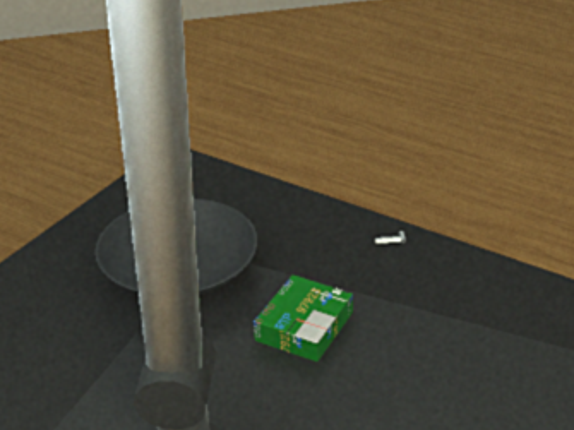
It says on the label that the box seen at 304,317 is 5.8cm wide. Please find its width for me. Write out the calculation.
Physical span ≈ 5.8 cm, as given
Answer: 5.8 cm
